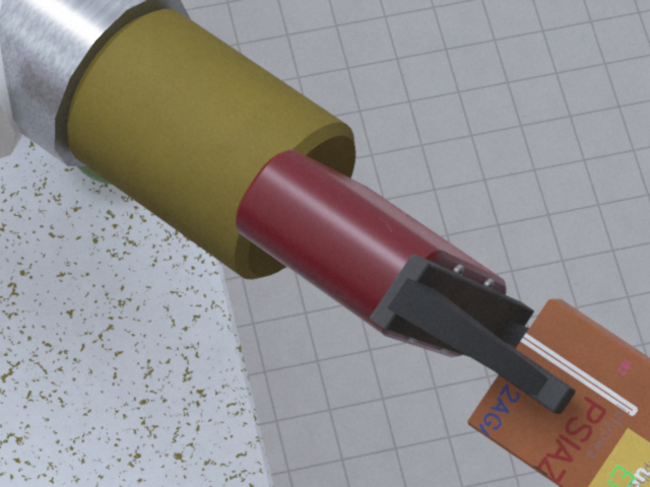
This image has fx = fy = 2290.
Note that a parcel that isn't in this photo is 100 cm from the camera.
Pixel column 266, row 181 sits 68 cm from the camera.
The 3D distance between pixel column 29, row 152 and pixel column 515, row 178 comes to 99 cm.
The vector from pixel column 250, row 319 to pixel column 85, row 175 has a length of 91 cm.
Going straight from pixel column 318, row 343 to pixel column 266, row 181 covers 123 cm.
